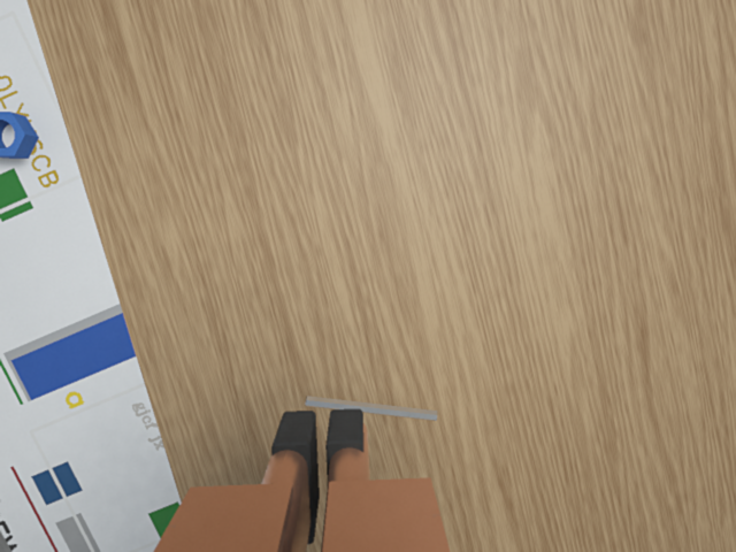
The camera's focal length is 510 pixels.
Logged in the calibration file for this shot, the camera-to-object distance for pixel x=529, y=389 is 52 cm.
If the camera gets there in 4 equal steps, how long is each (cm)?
13 cm
